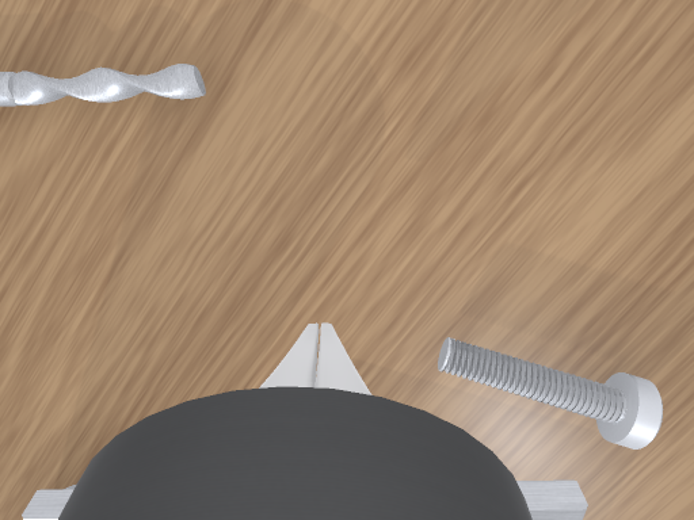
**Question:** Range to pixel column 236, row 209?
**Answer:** The range from the camera to pixel column 236, row 209 is 6.4 inches.

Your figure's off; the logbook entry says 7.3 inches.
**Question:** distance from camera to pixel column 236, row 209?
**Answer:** Seen from the camera, pixel column 236, row 209 lies at a depth of 7.3 inches.

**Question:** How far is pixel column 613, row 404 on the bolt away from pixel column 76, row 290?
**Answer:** The segment joining pixel column 613, row 404 on the bolt and pixel column 76, row 290 has a length of 8.5 inches.

